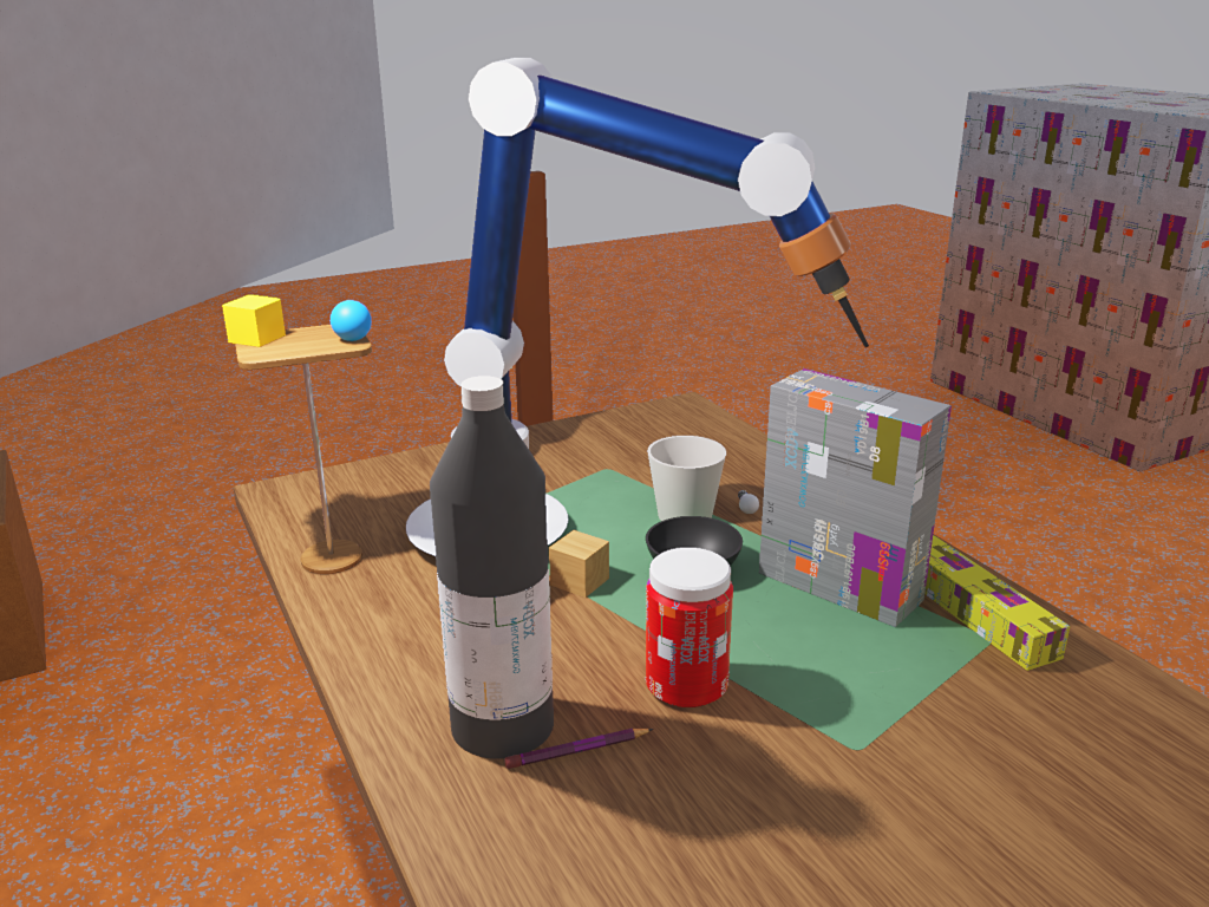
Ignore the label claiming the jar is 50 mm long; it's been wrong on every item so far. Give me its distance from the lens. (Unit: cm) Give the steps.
Physical size ≈ 13.6 cm
Edges: (689, 548), (689, 706)
Size in the image = 706 − 548 = 158 px
Focal length ≈ 1030 px
Depth = focal length × physical size / size in the image = 1030 × 13.6 / 158 = 88.7 cm
